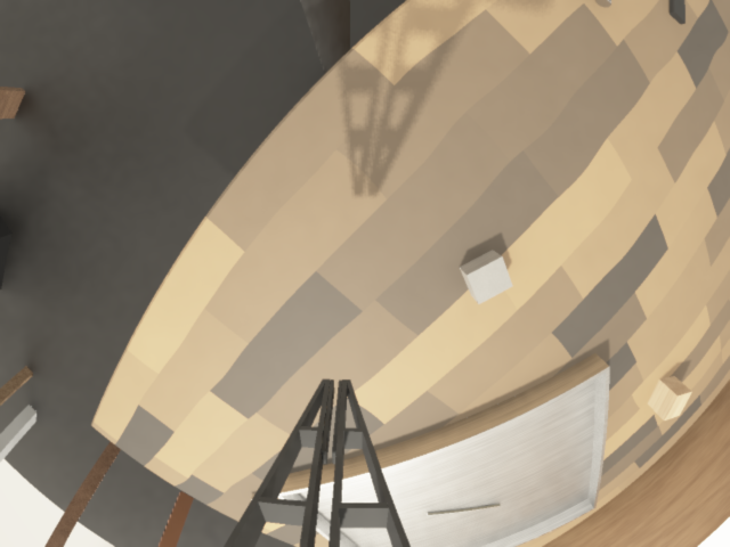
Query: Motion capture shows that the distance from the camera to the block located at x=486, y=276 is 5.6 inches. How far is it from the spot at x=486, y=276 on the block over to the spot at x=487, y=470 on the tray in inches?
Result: 6 inches
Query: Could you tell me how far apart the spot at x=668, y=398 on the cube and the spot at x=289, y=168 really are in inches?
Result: 12 inches
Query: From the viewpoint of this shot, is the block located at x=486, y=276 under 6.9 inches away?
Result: yes
